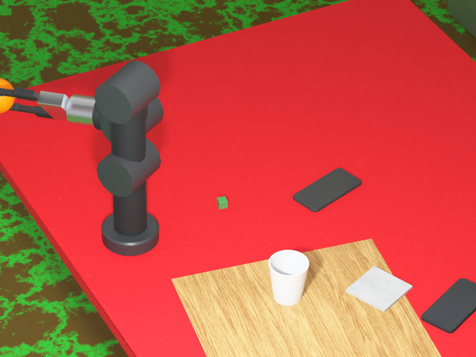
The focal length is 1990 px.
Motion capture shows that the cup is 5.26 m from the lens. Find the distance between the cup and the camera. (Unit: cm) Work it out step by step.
Distance from the camera ≈ 526.0 cm (given)
Answer: 526.0 cm
